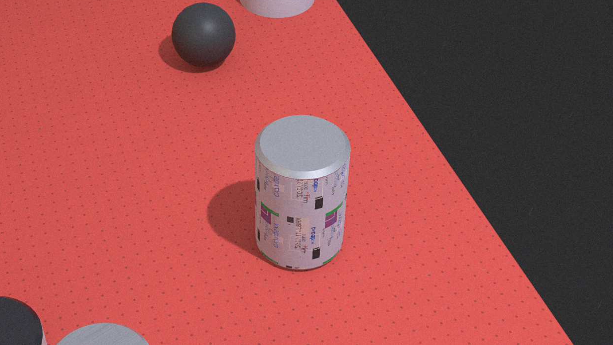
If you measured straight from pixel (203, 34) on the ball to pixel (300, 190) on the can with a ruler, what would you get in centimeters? Approximately 28.4 centimetres.
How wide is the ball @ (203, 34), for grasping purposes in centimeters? Approximately 6.5 centimetres.
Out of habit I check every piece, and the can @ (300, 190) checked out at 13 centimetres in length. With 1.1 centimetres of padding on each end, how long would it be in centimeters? 15.2 centimetres.
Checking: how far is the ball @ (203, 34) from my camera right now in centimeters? Approximately 92.8 centimetres.
